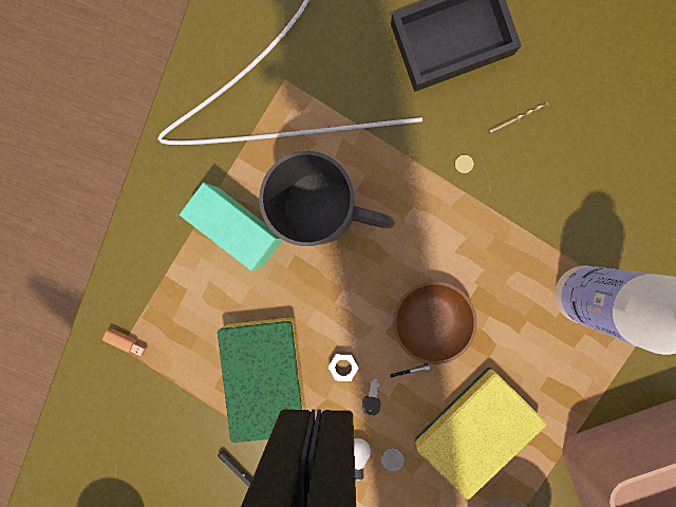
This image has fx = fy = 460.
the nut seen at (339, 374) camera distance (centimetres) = 46
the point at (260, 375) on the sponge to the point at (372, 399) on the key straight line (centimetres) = 11
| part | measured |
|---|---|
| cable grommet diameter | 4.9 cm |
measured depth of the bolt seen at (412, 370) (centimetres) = 46
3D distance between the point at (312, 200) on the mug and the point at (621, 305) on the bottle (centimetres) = 28
